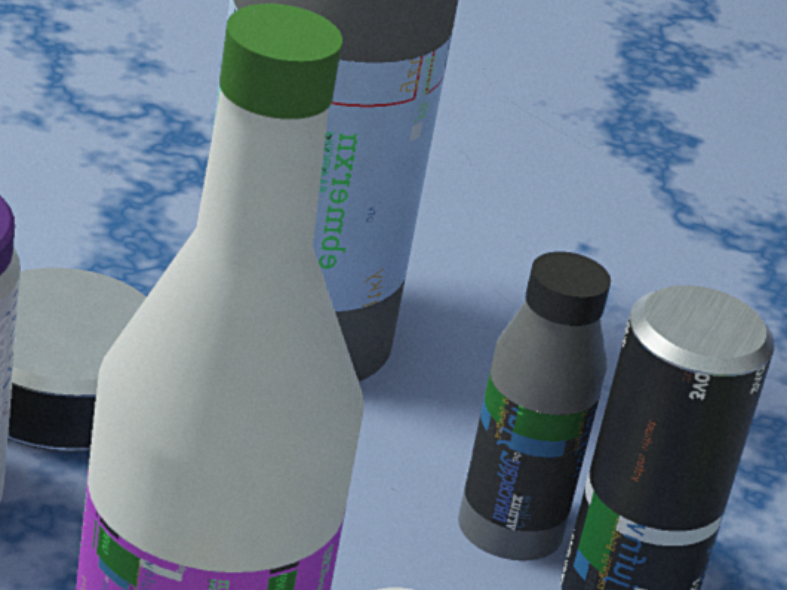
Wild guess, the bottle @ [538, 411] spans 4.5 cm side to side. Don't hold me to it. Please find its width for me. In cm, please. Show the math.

Distance ≈ 93.5 cm
Opposite edges: (486, 392), (593, 419)
Size in the image = √((593 − 486)² + (419 − 392)²) = 110 px
Focal length ≈ 2470 px
Real size = distance × size in the image ÷ focal length = 93.5 × 110 ÷ 2470 = 4.2 cm
